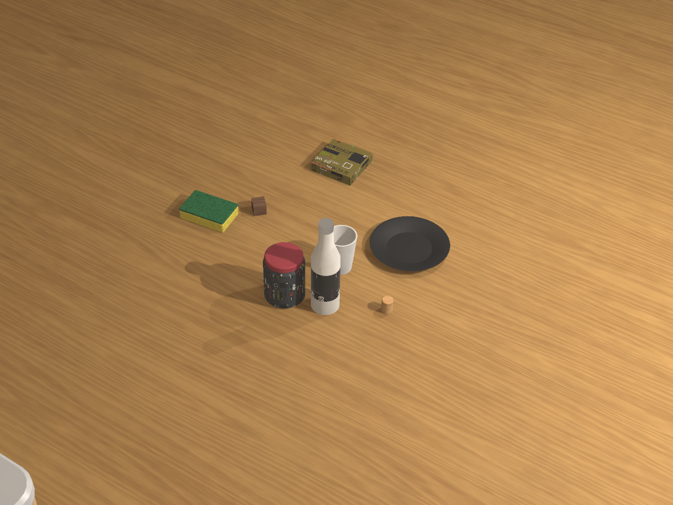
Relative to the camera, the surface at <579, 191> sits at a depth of 2.62 m.
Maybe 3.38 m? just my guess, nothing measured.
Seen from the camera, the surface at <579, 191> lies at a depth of 2.62 m.
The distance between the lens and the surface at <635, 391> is 2.19 m.
